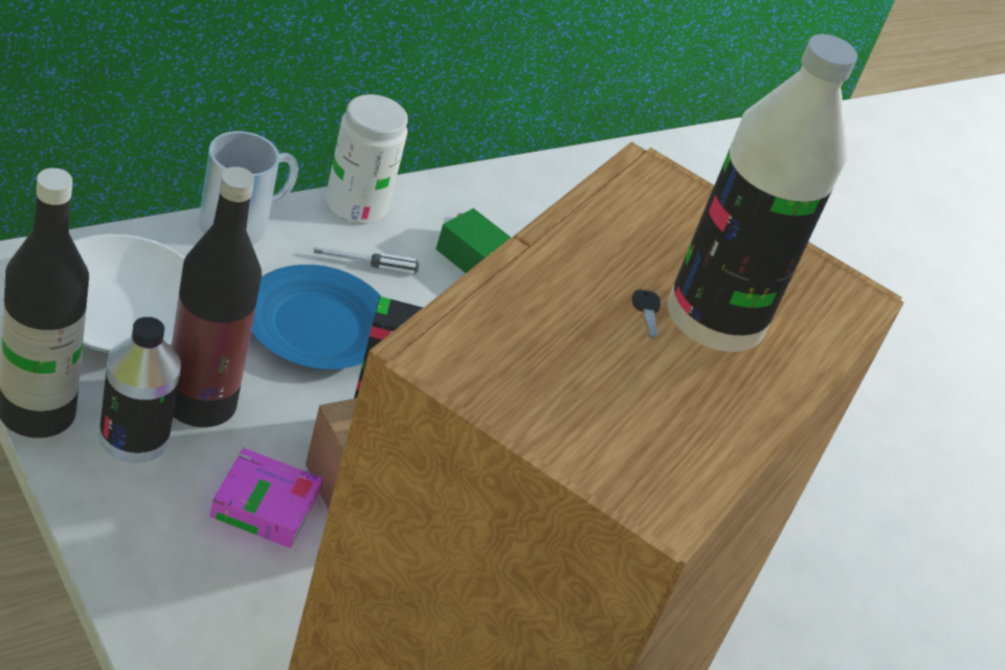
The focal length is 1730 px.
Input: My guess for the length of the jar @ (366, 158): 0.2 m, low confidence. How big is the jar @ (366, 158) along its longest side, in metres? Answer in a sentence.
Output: I'd say 0.15 m.
